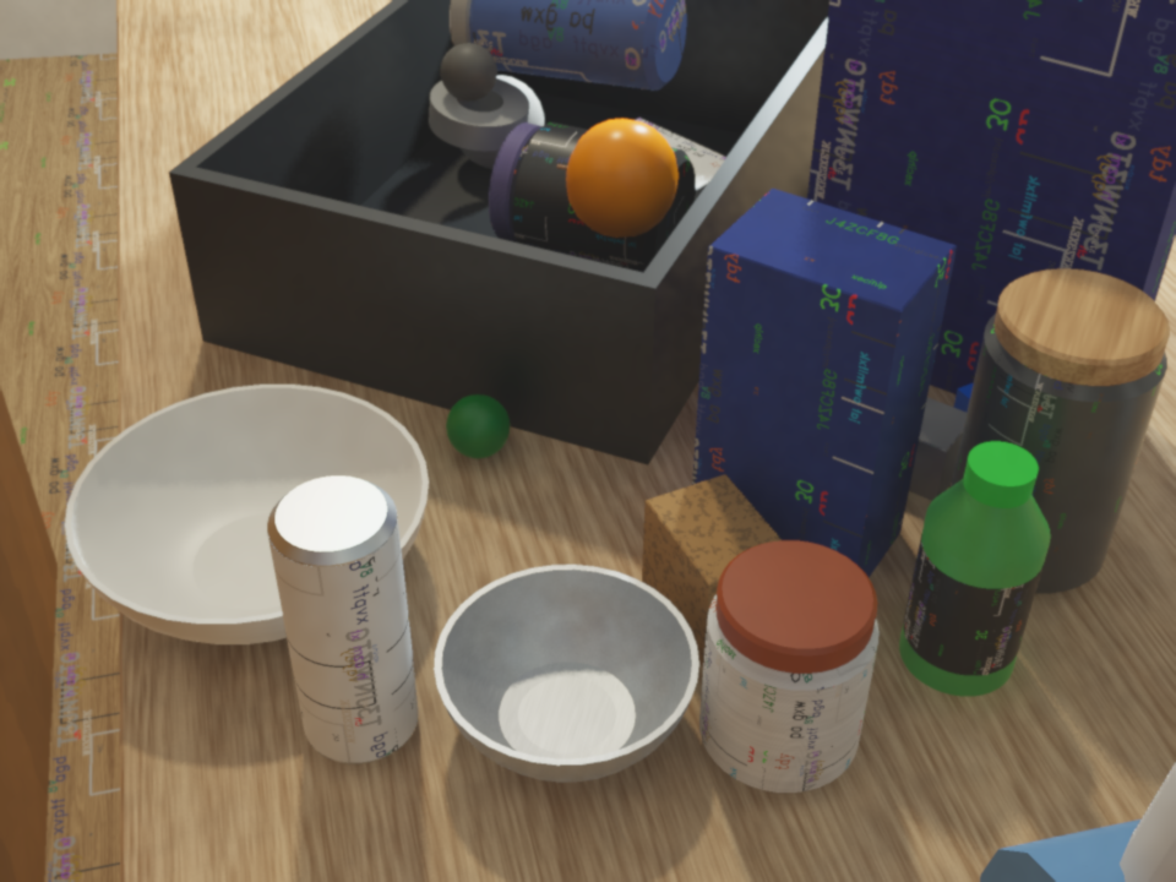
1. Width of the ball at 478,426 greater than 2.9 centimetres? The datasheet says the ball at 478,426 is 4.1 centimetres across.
yes
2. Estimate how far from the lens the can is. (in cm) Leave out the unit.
70.7
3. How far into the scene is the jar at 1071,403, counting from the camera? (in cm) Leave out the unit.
78.5
